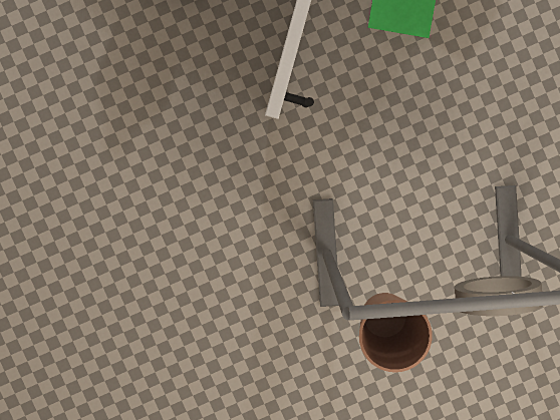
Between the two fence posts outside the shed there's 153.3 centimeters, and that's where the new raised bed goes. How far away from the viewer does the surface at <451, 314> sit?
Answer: About 133.3 centimeters.
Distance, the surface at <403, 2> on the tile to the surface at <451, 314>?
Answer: That's roughly 47.3 centimeters.
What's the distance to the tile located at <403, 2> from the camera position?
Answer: About 128 centimeters.
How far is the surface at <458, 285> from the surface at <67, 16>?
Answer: The distance is about 69.1 centimeters.
